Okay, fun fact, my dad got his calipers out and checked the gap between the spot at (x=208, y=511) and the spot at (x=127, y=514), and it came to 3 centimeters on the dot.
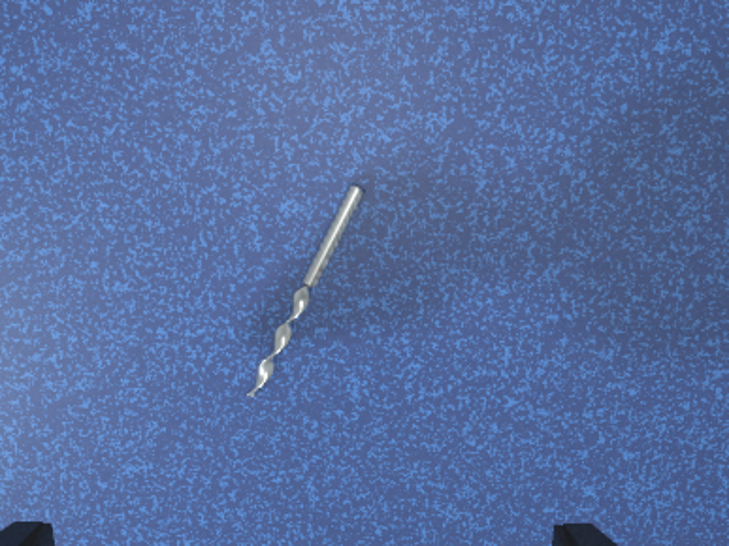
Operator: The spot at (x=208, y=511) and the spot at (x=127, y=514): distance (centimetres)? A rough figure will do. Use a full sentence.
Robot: In the real scene, the spot at (x=208, y=511) and the spot at (x=127, y=514) are separated by 3 centimeters, point to point.
